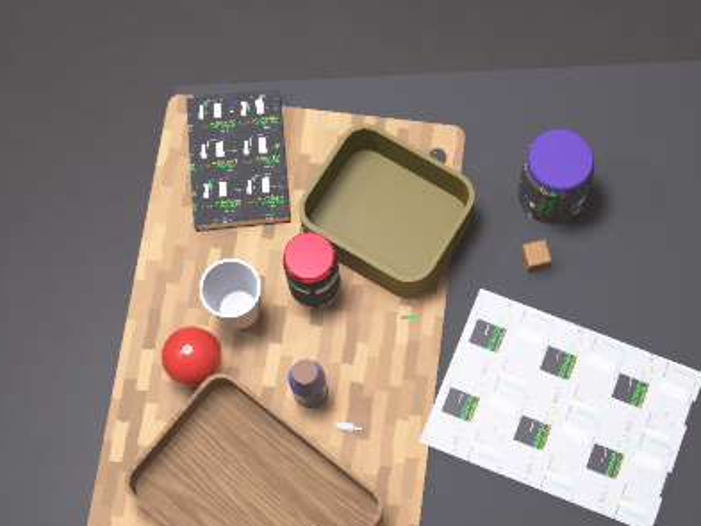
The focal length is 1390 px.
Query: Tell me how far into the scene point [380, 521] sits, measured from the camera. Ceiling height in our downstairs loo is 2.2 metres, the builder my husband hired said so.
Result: 1.67 metres
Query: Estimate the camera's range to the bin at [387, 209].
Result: 1.79 metres
